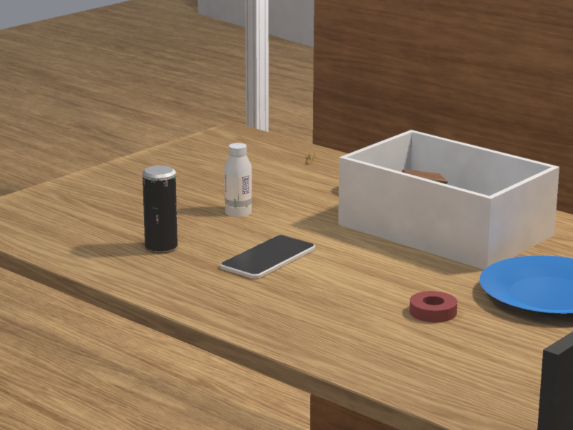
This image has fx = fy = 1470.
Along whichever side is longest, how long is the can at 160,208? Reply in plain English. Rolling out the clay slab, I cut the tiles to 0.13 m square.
The true length of the can at 160,208, not its pixel size, is 0.14 m.
